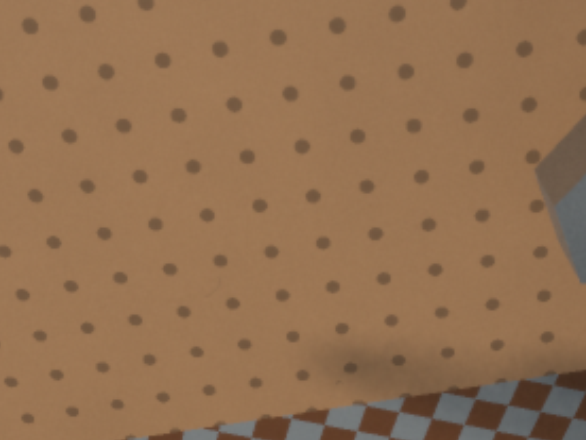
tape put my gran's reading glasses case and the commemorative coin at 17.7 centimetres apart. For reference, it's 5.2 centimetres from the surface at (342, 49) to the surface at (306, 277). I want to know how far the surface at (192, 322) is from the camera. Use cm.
approx. 19.3 centimetres

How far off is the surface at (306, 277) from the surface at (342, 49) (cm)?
5.2 centimetres

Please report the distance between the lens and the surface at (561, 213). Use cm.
approx. 15.9 centimetres

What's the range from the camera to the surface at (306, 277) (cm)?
approx. 18.7 centimetres

